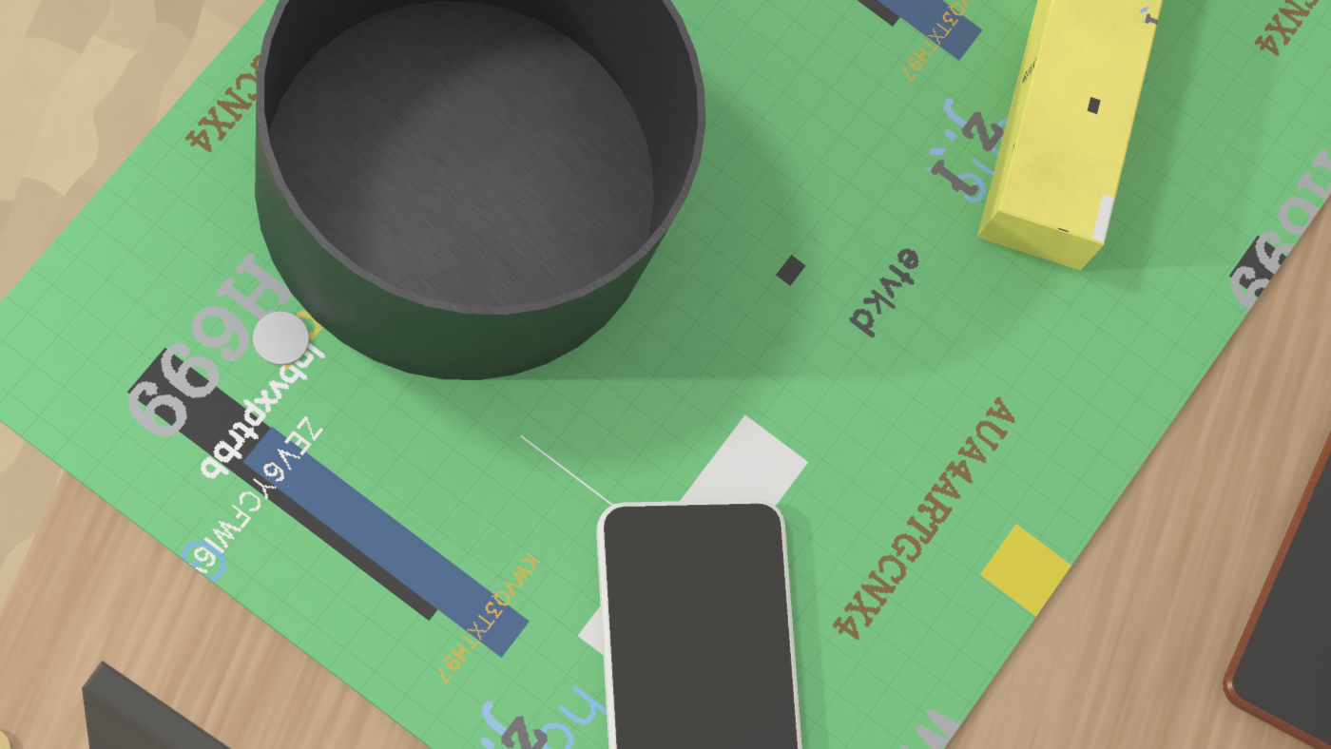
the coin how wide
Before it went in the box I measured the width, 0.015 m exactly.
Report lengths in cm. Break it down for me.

Actual span ~ 1.5 cm (your figure)
There's nothing to calculate: the width is 1.5 cm.
